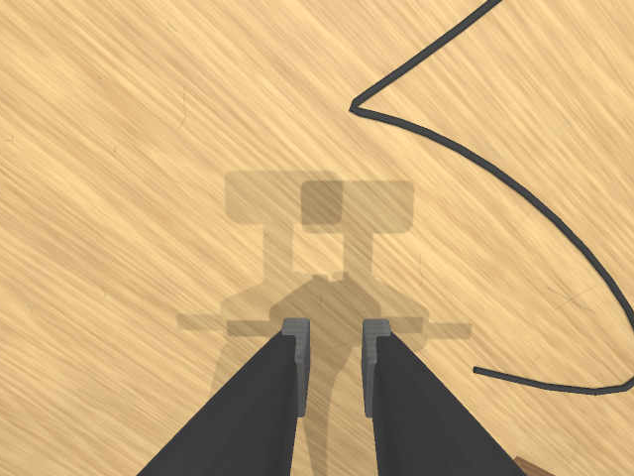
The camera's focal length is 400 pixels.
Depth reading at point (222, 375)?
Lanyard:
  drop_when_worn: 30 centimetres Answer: 25.2 centimetres
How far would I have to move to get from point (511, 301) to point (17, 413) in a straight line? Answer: 31.8 centimetres
